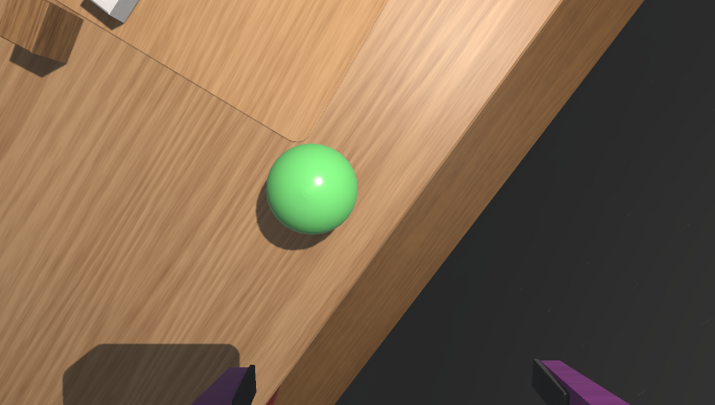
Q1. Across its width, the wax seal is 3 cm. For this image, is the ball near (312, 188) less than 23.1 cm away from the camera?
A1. Yep.

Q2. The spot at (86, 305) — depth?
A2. I'd say 26.4 cm.

